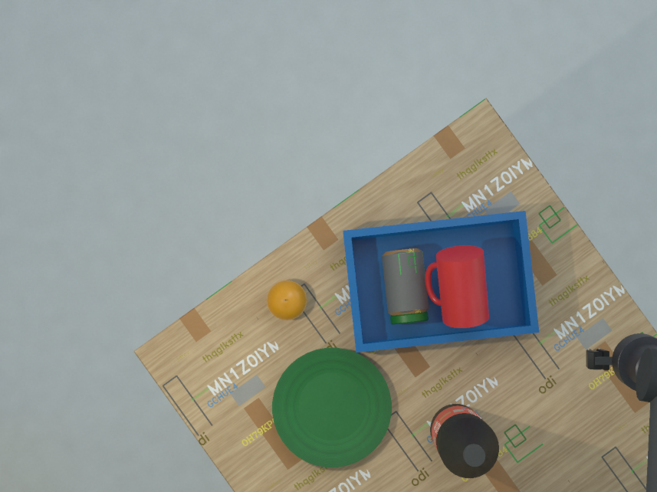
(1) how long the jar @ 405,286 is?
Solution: Roughly 12 centimetres.
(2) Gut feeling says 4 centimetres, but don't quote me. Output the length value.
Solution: Roughly 12 centimetres.
